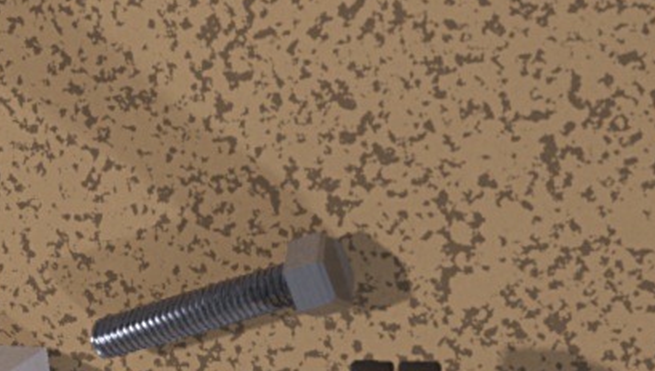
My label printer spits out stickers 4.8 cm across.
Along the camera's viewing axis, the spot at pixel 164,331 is 21.2 cm out.
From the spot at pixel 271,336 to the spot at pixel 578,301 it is 7 cm.
